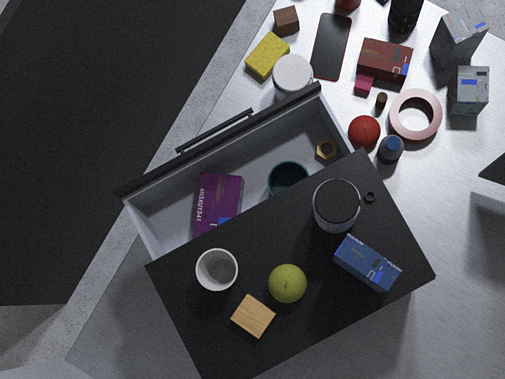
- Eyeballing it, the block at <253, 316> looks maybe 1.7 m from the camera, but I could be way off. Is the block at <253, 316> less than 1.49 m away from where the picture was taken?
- yes
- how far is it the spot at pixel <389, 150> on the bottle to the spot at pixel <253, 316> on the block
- Close to 0.48 m.
